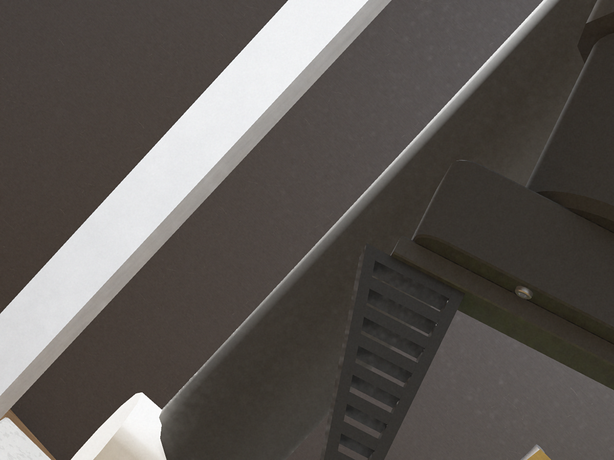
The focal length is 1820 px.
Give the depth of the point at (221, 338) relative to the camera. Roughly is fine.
Approximately 125 inches.

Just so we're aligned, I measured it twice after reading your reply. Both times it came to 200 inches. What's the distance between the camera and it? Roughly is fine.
200 inches.

